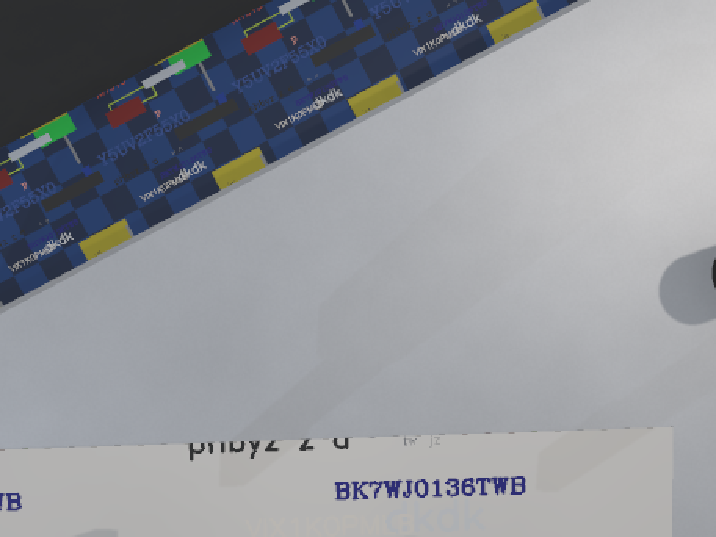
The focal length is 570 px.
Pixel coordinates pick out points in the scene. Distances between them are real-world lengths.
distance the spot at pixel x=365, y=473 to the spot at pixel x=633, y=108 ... 13.4 centimeters
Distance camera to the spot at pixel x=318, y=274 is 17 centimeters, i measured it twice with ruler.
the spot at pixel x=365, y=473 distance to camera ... 17.4 centimeters
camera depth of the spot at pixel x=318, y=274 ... 17 centimeters
